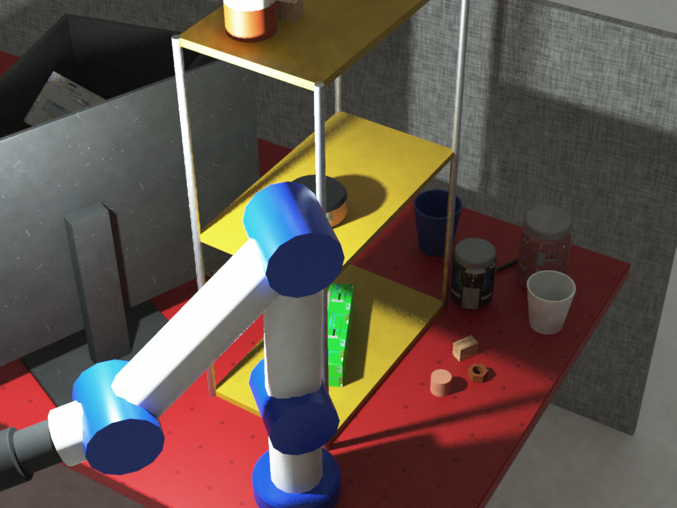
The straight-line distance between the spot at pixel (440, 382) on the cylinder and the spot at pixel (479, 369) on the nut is 8 centimeters.
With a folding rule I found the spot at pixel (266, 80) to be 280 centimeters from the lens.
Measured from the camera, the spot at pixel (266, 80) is 280 centimeters away.
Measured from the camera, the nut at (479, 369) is 196 centimeters away.
